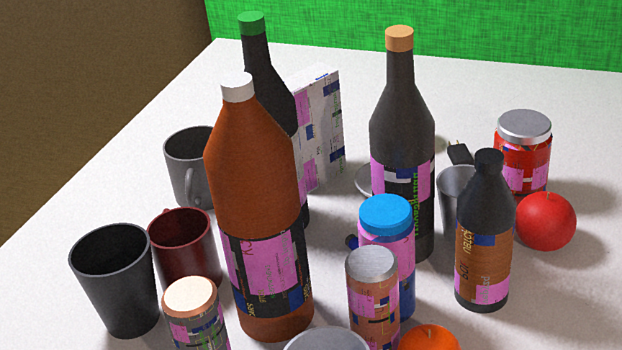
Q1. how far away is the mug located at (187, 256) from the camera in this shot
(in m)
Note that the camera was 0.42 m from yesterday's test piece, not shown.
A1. 0.814

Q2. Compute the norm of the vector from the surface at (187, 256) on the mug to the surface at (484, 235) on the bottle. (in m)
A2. 0.336

